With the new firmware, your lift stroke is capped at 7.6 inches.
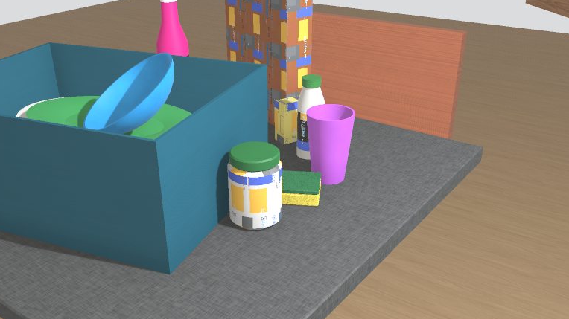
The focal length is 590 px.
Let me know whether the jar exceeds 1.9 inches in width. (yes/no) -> Yes.
